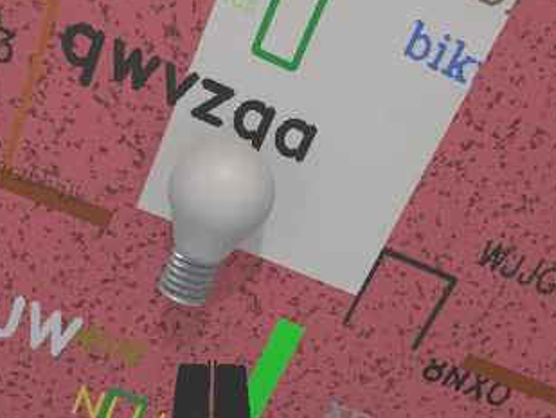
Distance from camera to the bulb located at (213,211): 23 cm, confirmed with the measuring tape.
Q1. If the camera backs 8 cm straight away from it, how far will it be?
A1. 31 cm

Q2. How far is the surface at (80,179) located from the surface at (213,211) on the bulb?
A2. 8.6 cm

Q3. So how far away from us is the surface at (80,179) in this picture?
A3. 26.8 cm

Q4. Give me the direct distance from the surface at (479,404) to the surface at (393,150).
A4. 17 cm

